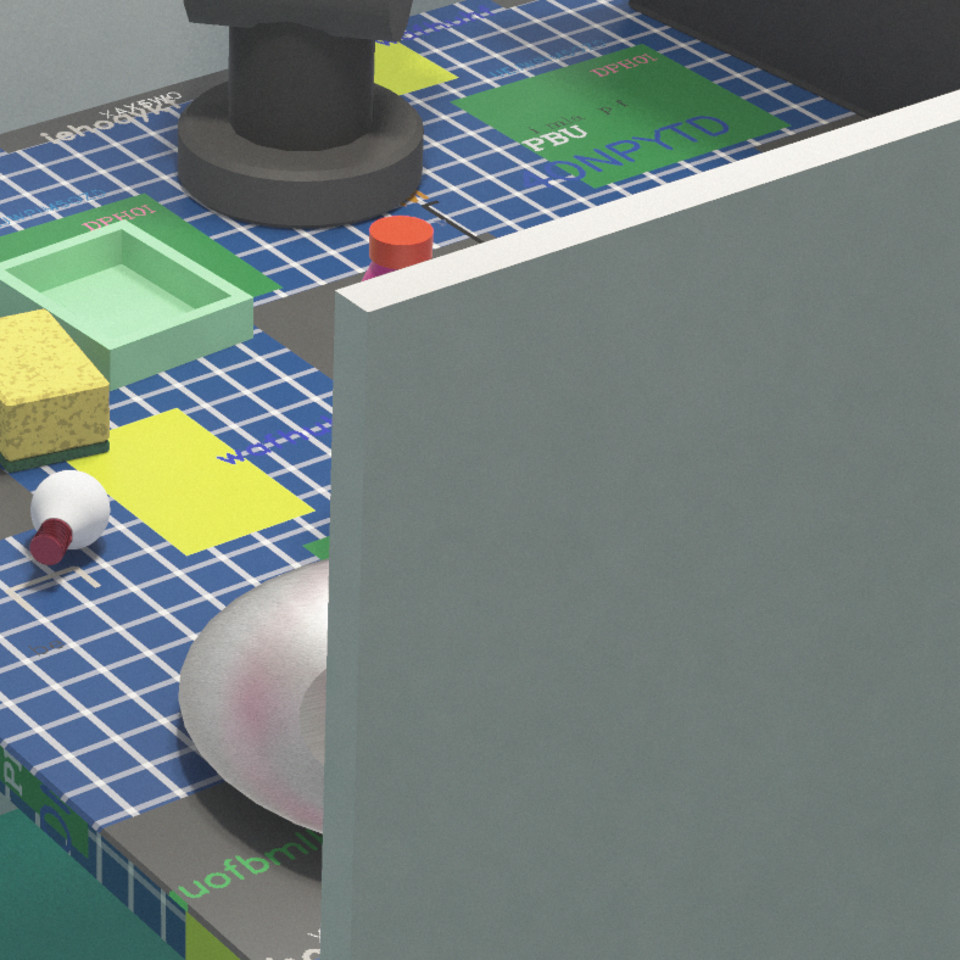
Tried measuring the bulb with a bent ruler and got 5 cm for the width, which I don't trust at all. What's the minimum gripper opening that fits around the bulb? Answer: 4 cm.
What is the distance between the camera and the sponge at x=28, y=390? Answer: 209 cm.
